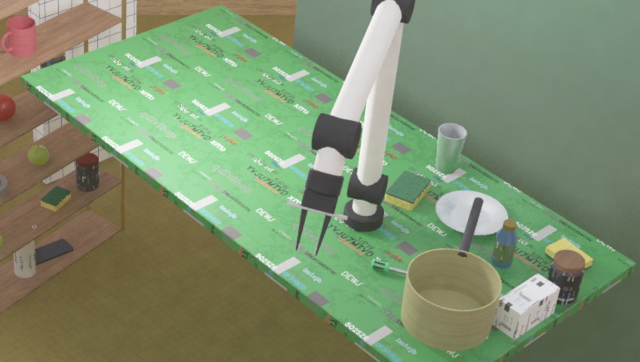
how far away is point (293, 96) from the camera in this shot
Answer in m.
about 3.43 m
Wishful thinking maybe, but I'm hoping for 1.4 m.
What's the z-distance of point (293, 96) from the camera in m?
about 3.43 m
